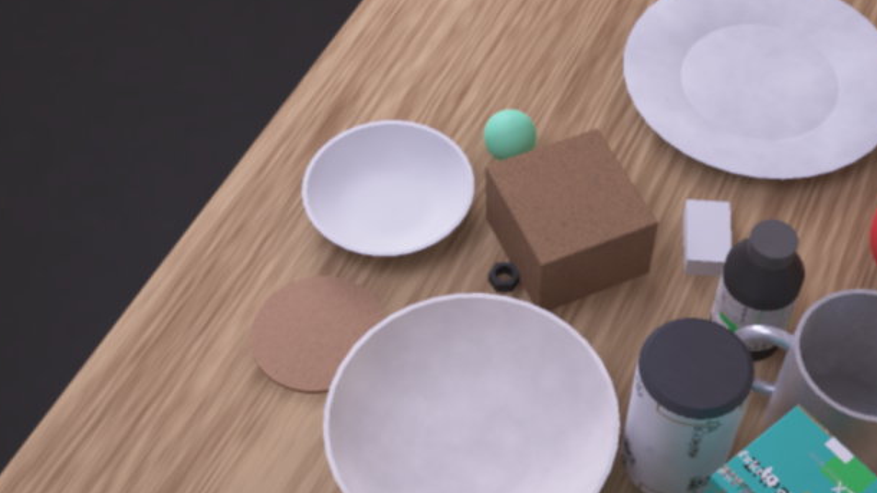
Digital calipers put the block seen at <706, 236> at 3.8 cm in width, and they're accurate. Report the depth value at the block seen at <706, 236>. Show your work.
Physical size: about 3.8 cm, as given
Endpoints: (685, 237), (729, 237)
Size in pixels = 729 - 685 = 44 px
Focal length: about 1250 px
Distance from the camera = focal length * physical size / size in pixels = 1250 * 3.8 / 44 = 108.0 cm
